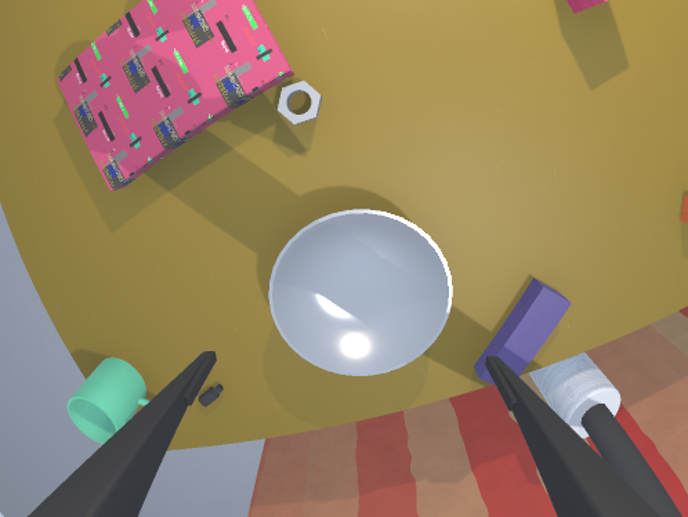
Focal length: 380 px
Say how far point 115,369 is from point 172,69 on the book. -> Approx. 33 cm
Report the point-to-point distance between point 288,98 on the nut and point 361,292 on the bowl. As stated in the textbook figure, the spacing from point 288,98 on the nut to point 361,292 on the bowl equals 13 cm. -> 13 cm
